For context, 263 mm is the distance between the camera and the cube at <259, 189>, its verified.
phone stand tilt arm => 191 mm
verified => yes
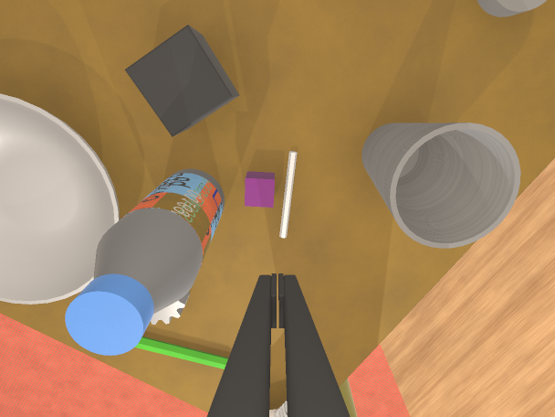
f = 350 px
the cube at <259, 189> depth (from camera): 263 mm
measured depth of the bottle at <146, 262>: 157 mm
